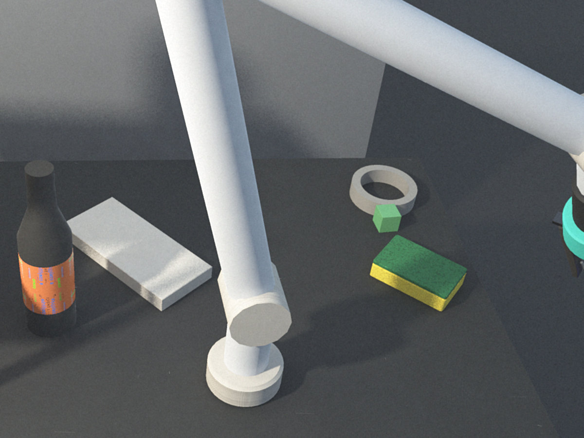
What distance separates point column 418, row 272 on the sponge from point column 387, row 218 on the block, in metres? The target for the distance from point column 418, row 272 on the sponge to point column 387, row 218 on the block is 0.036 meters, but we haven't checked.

0.118 meters

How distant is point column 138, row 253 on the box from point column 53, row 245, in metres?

0.197 meters

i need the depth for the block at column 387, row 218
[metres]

1.24 meters

